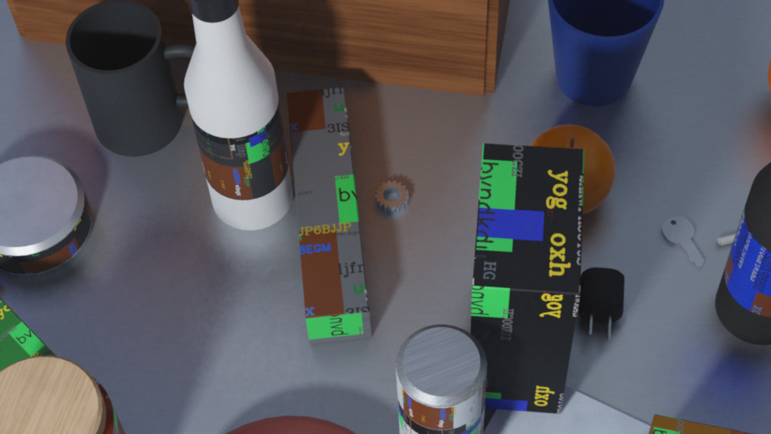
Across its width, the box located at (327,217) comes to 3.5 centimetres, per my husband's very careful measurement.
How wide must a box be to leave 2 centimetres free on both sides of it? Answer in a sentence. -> That comes to 7.5 centimetres.
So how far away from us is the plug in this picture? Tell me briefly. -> Depth: 81.3 centimetres.
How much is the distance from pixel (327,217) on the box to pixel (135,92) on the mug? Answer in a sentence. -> It comes to 13.6 centimetres.
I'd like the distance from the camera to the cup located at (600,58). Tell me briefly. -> 86.1 centimetres.
